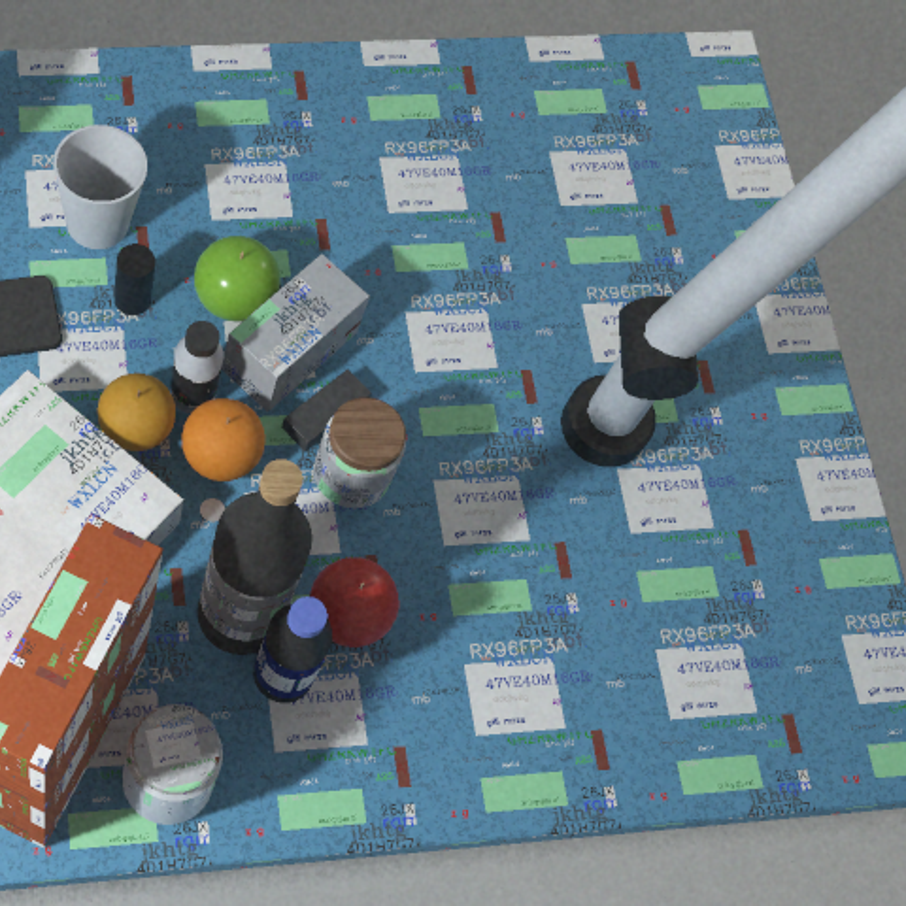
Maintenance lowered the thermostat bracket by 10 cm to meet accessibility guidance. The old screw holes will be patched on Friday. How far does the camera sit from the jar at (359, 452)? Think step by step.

Real size ≈ 10.4 cm
Endpoints: (341, 505), (378, 400)
Size in pixels = √((378 - 341)² + (505 - 400)²) = 111 px
Focal length ≈ 1750 px
Distance from the camera = focal length · real size / size in pixels = 1750 · 10.4 / 111 = 164.0 cm
